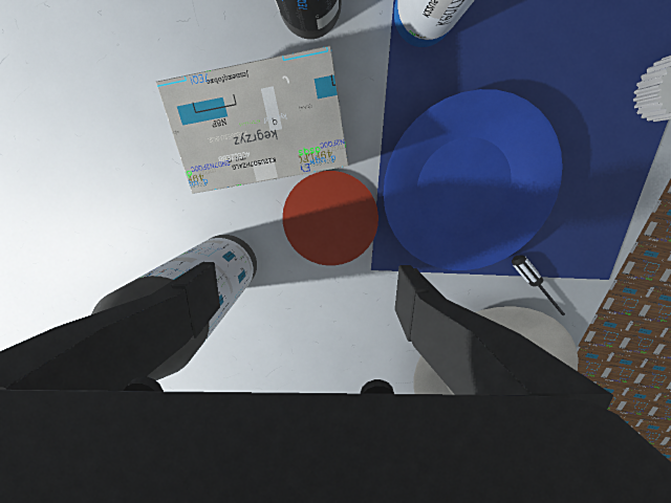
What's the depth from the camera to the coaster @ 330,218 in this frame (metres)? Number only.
0.276

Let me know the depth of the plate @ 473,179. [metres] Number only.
0.264

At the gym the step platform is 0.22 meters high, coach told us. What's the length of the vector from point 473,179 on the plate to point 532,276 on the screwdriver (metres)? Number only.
0.121

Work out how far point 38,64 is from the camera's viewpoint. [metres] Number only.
0.243

